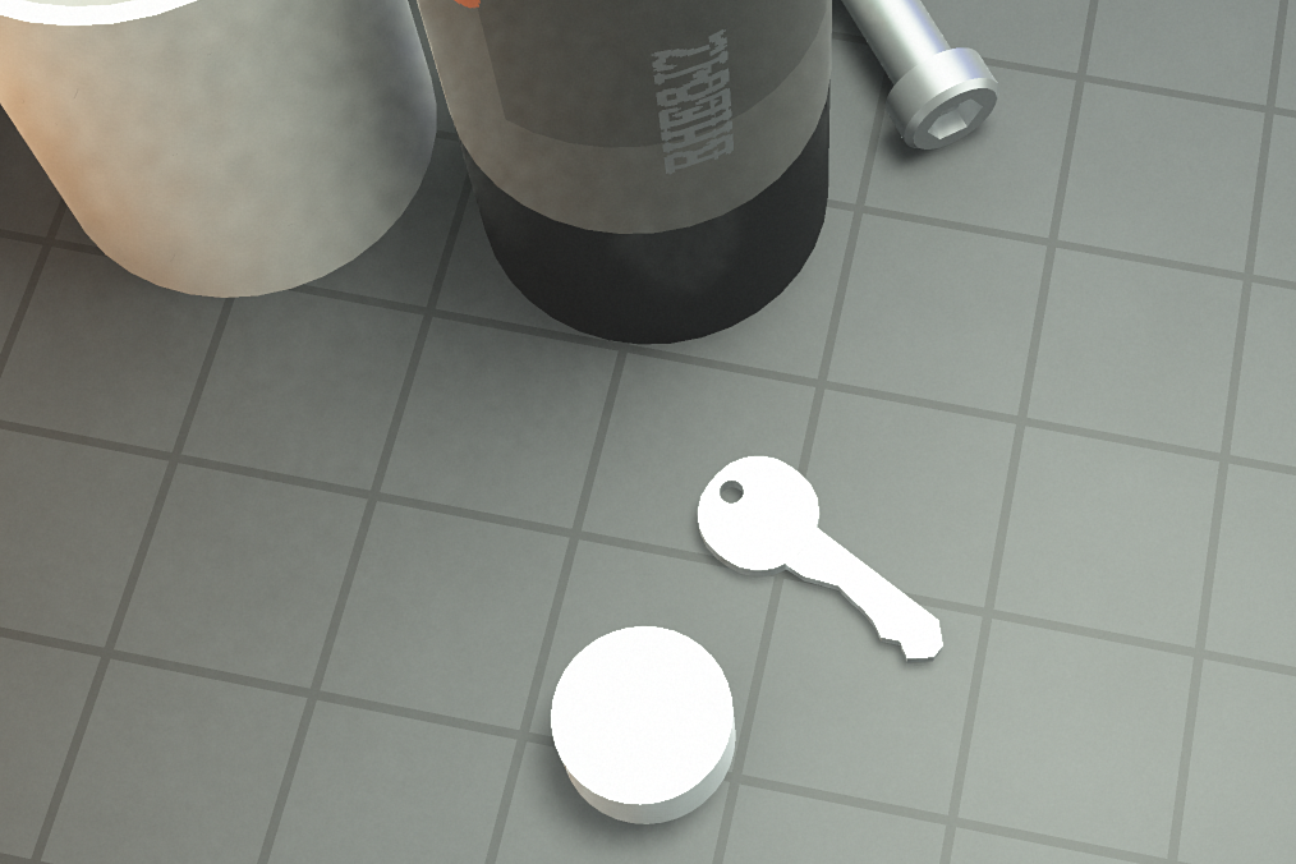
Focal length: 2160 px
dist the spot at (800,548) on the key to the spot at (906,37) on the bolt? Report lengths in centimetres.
9 cm
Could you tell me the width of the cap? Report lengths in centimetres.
2.7 cm
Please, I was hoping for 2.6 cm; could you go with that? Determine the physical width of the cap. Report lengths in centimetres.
2.7 cm
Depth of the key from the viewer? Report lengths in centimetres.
34.2 cm
